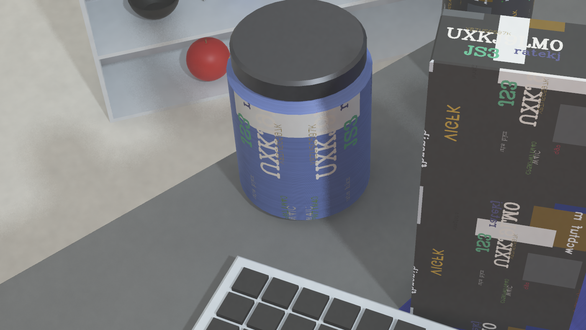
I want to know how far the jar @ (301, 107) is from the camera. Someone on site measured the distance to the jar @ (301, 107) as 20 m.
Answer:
It looks closer to 20.3 inches, so I'd double-check that 20 m.
